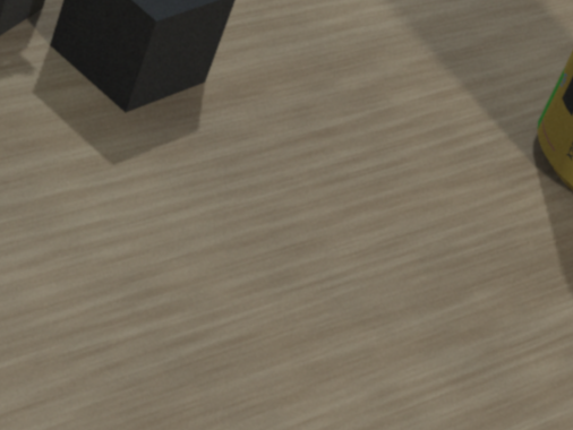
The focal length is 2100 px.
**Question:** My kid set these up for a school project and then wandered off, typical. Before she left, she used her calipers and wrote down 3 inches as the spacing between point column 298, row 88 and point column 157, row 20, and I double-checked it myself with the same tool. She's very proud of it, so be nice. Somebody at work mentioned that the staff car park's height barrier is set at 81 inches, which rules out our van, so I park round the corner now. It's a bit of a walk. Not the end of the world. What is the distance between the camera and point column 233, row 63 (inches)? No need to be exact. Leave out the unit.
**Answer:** 27

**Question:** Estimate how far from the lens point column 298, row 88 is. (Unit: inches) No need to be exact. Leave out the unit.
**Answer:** 27

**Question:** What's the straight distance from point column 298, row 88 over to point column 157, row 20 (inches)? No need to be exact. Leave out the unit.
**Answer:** 3

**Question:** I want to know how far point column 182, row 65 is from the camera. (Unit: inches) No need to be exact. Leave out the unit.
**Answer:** 26

